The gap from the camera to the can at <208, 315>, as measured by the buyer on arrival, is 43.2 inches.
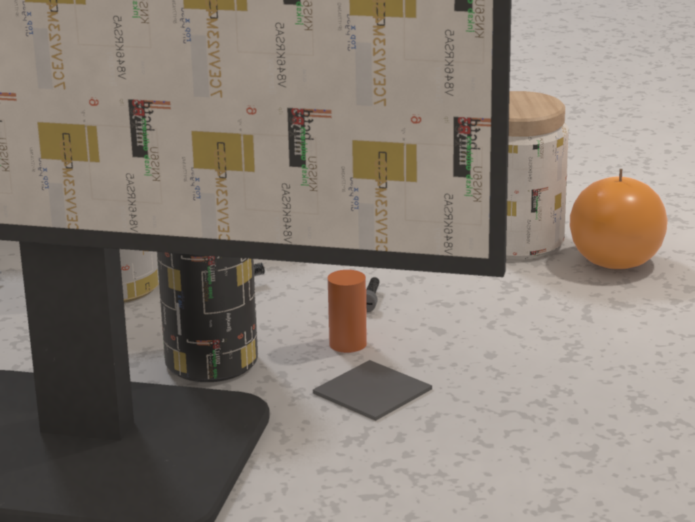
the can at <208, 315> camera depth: 43.2 inches
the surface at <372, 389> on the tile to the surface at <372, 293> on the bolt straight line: 5.2 inches
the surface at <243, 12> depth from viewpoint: 34.9 inches
